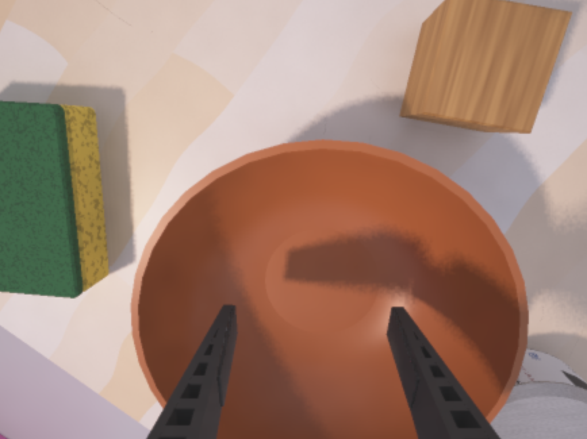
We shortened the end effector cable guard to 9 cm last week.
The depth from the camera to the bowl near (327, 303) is 19 cm.
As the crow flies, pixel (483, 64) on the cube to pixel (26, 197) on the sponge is 20 cm.
